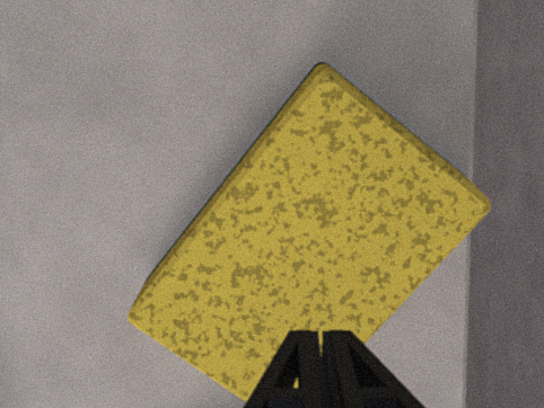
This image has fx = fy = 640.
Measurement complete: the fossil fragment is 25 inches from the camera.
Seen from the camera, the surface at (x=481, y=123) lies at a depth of 32.2 inches.
